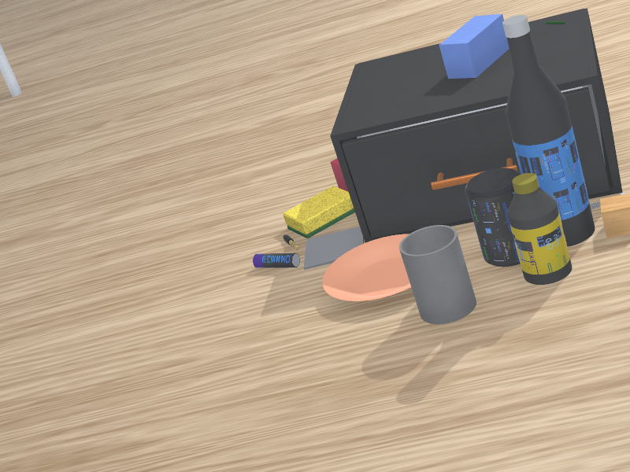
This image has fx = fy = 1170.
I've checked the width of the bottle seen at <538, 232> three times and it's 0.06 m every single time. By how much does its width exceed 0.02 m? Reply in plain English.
That would be 0.04 m.

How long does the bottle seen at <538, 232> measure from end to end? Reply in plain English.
0.14 m.

